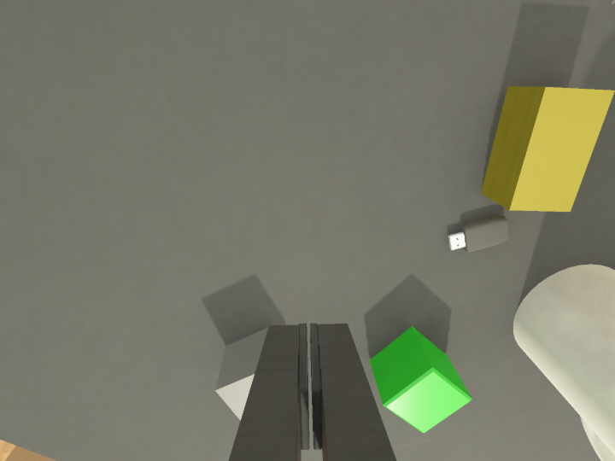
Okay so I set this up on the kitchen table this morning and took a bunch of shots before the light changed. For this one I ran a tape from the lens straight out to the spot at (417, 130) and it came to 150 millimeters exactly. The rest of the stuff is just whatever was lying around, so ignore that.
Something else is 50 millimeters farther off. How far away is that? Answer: That would be 200 millimeters.
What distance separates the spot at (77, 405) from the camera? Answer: The depth is 203 millimeters.
